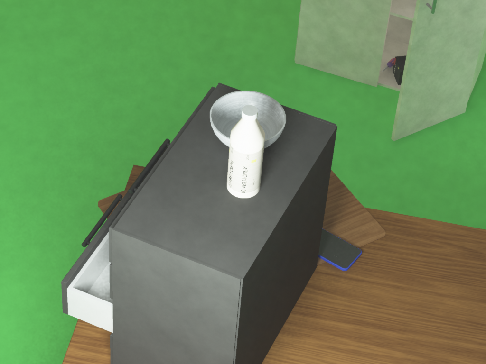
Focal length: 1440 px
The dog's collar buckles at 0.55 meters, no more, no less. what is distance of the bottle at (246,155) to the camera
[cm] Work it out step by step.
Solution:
True size: about 6.4 cm
Opposite edges: (229, 149), (263, 153)
Size in the image = sqrt((263 - 229)^2 + (153 - 149)^2) = 34 px
Distance from the camera = focal length * true size / size in the image = 1440 * 6.4 / 34 = 271.1 cm
